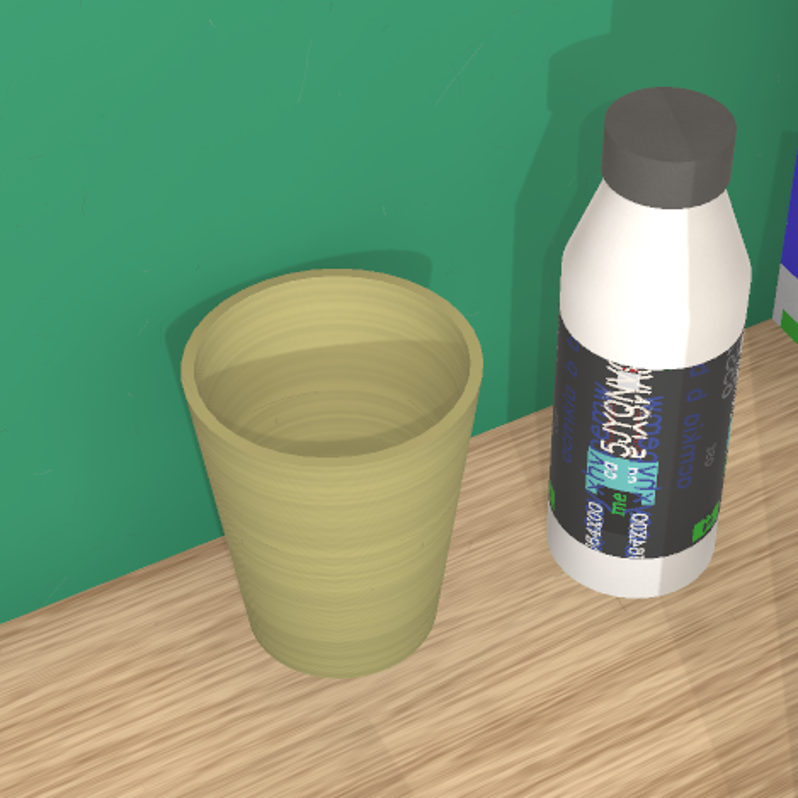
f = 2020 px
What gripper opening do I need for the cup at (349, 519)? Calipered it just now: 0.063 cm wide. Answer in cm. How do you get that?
0.063 cm can't be right, so I'll go by the picture.
Distance ≈ 47.0 cm
Edges: (216, 505), (470, 434)
Apparent size = √((470 - 216)² + (505 - 434)²) = 264 px
Physical size = distance · apparent size / focal length = 47.0 · 264 / 2020 = 6.1 cm
